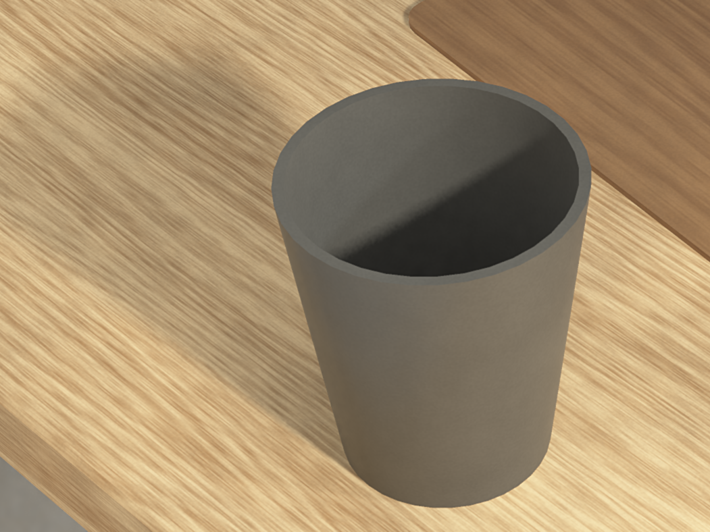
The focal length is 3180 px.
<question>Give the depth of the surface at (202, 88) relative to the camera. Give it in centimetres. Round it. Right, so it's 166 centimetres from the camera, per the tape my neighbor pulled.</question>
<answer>166 centimetres</answer>
